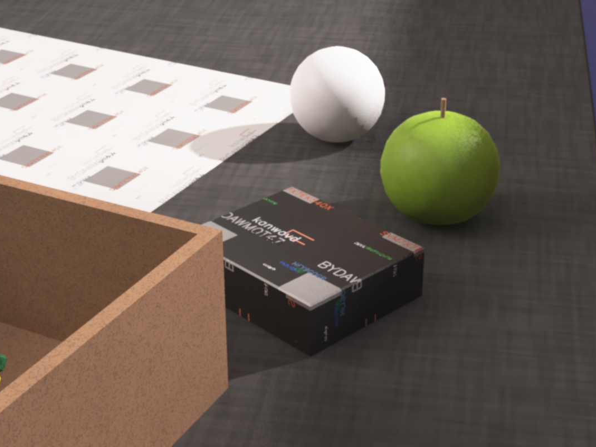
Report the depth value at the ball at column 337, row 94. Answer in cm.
approx. 69.5 centimetres
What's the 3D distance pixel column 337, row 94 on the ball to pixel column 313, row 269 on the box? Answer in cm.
approx. 18.1 centimetres
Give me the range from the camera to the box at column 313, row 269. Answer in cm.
approx. 54.1 centimetres
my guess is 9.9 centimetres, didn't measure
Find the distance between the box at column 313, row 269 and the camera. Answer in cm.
approx. 54.1 centimetres
